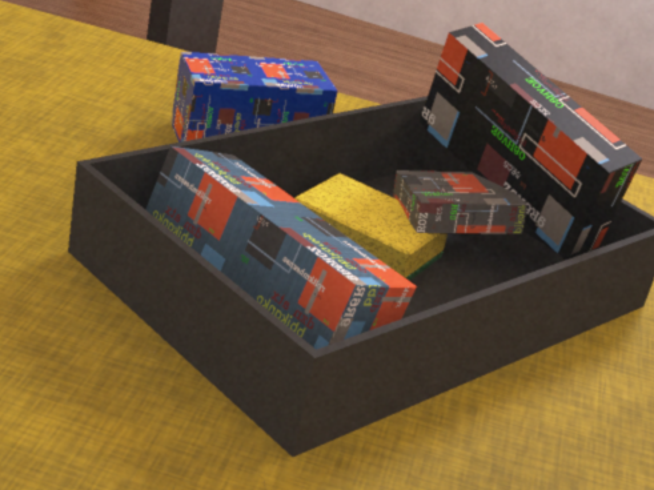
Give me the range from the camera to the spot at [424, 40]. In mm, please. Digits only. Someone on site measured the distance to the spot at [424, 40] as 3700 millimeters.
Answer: 3700
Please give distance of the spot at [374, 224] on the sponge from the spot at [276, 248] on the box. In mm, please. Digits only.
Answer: 166
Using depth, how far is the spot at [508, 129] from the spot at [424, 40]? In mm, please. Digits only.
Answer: 2800
